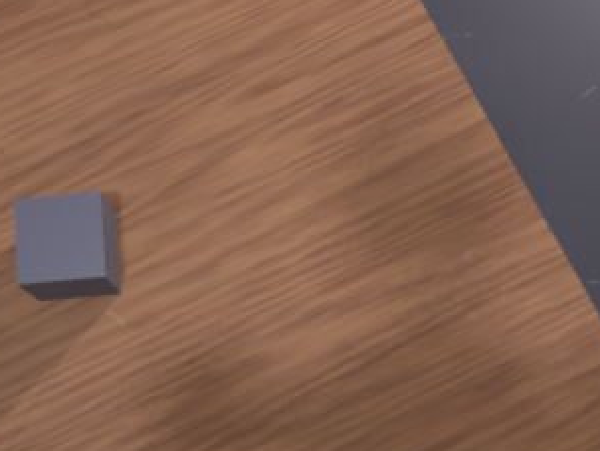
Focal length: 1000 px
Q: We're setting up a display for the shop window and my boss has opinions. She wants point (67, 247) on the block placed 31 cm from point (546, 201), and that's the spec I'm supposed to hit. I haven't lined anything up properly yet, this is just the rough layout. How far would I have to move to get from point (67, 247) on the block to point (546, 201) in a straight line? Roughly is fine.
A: 18 cm
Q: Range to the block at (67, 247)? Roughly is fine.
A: 35 cm
